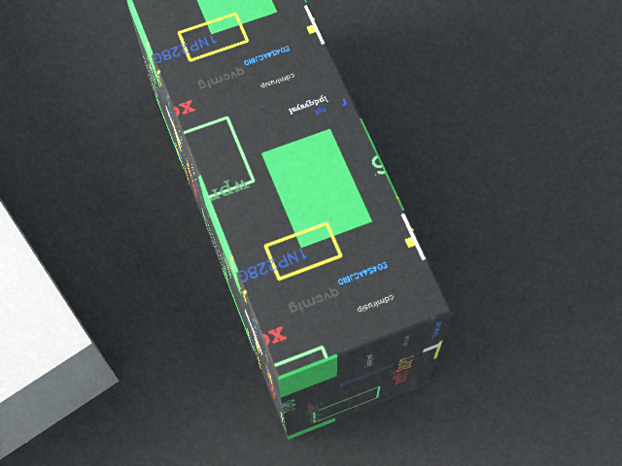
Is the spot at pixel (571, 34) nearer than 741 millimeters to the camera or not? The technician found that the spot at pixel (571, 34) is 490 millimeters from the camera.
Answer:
yes
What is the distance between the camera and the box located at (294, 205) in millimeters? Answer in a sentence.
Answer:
The distance between the lens and the box located at (294, 205) is 355 millimeters.
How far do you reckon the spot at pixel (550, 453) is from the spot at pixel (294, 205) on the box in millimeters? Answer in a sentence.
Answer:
Taking depth into account, the spot at pixel (294, 205) on the box and the spot at pixel (550, 453) are 151 millimeters apart.
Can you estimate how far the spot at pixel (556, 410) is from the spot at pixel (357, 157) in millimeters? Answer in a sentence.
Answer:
The distance from the spot at pixel (357, 157) to the spot at pixel (556, 410) is 141 millimeters.
